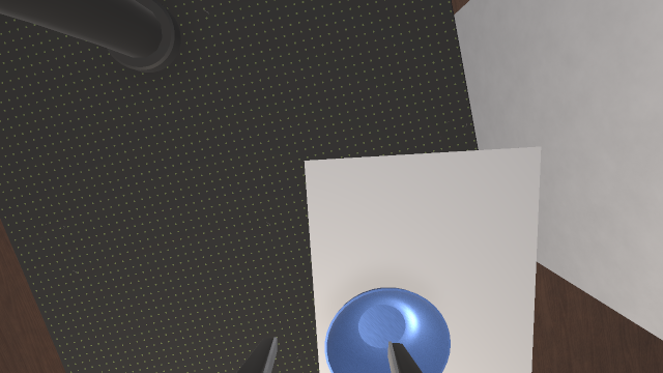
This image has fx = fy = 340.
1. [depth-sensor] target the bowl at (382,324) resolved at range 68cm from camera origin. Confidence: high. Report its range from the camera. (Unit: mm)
680mm
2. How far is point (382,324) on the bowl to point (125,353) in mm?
531mm
